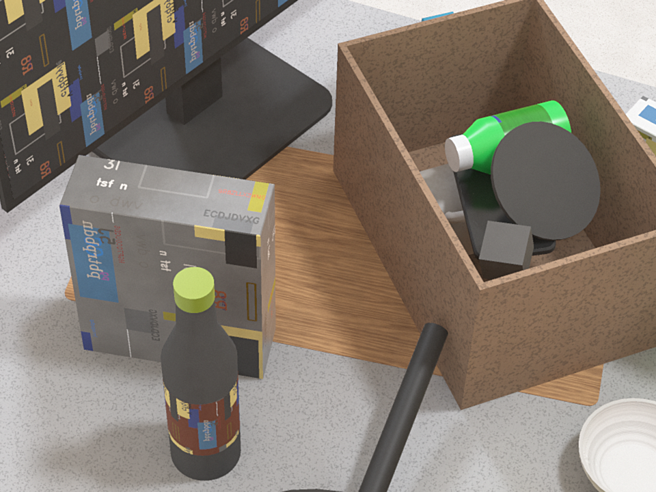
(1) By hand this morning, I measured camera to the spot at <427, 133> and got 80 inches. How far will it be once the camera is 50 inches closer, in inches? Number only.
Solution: 30
